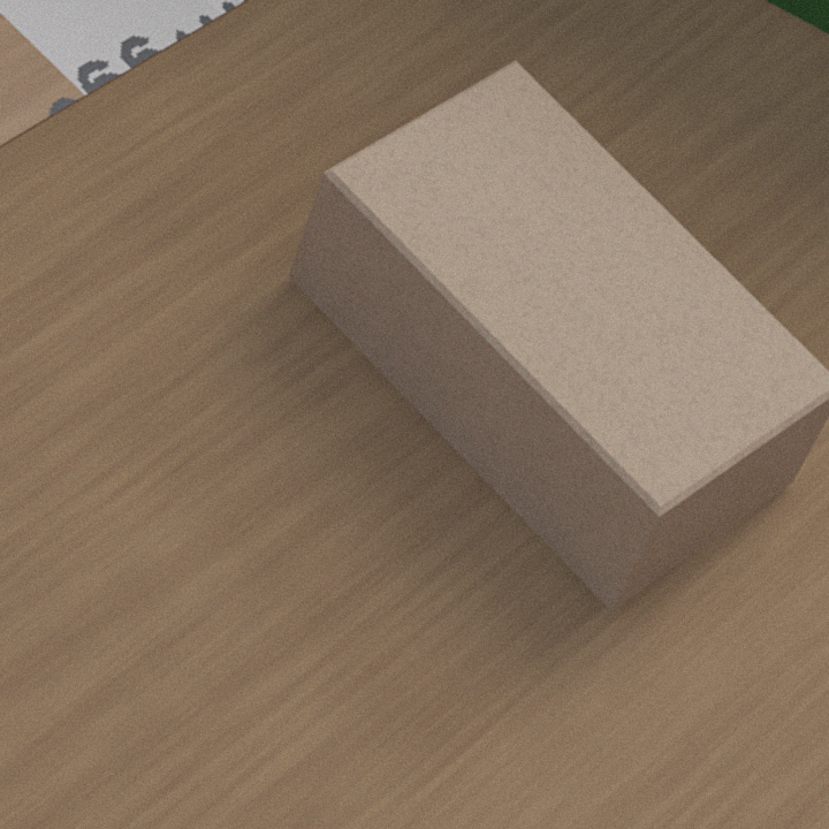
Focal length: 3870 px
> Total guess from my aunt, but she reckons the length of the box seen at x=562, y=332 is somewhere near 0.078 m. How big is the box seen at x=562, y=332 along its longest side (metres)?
0.074
